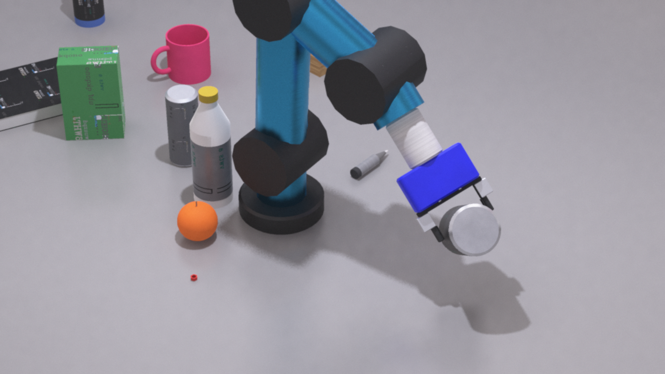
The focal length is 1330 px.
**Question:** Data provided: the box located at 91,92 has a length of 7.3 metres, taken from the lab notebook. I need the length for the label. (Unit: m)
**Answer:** It looks closer to 0.16 metres, so I'd double-check that 7.3 metres.

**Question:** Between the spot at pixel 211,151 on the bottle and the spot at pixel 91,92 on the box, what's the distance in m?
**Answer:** That's roughly 0.29 metres.

